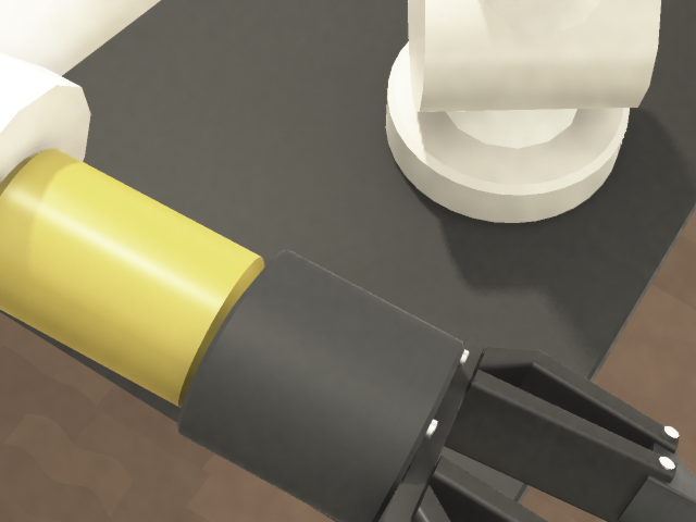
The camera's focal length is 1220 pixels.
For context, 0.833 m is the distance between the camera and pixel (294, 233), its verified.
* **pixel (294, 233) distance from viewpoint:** 0.833 m
